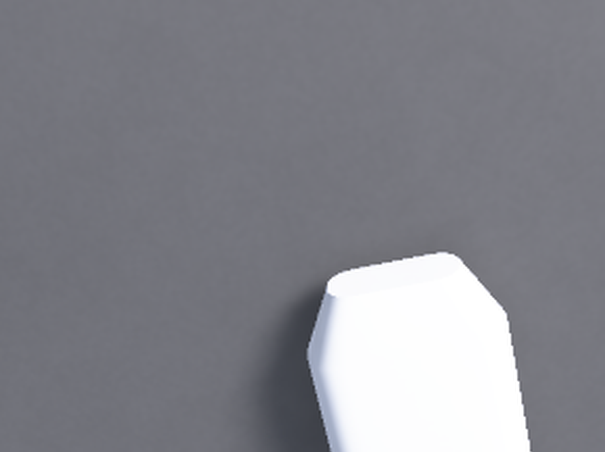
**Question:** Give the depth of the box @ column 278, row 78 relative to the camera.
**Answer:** 102 mm

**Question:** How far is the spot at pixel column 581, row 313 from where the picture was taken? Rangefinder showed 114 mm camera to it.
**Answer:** 114 mm

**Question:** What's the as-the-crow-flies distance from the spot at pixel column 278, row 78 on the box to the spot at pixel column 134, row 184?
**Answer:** 17 mm

